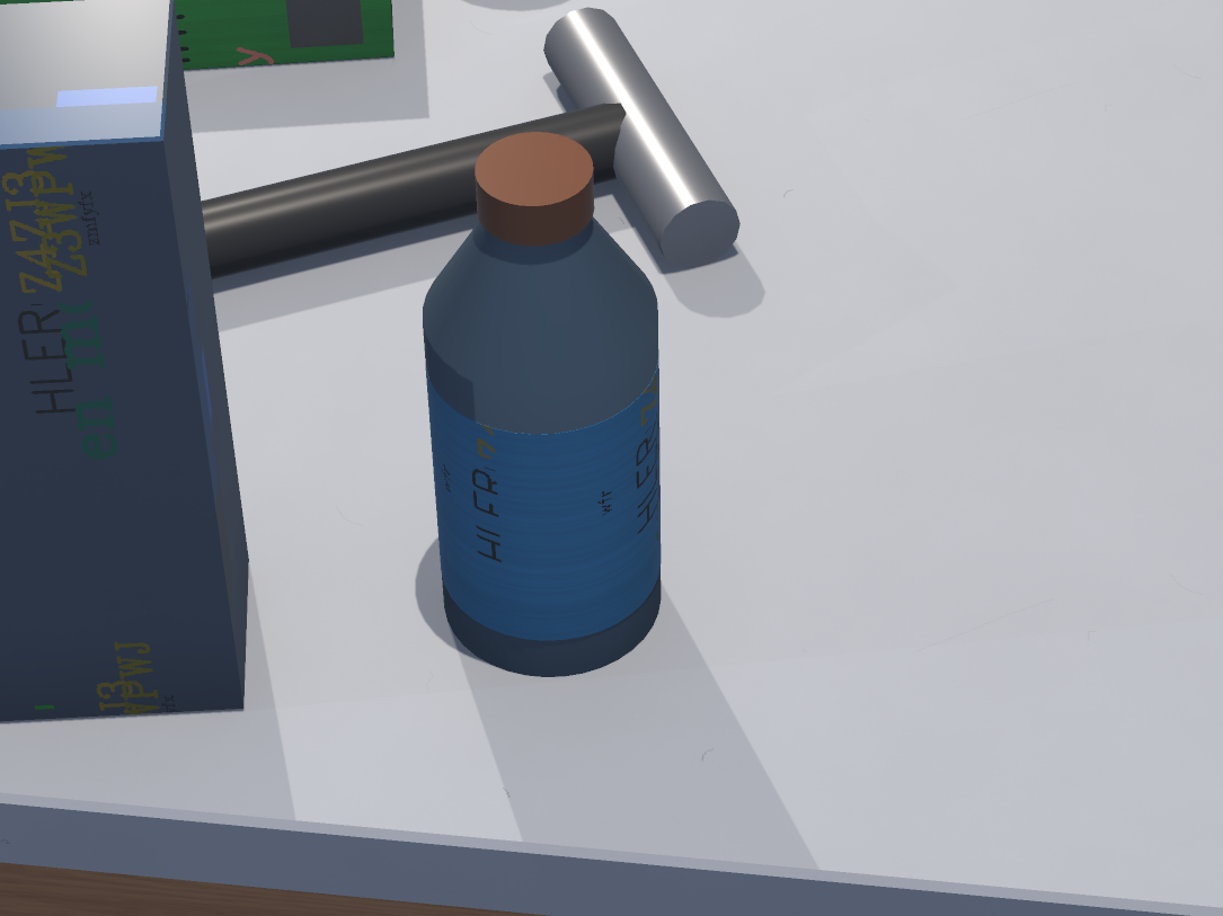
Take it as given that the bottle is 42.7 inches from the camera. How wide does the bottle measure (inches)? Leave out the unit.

3.1

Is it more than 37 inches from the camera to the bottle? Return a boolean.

True

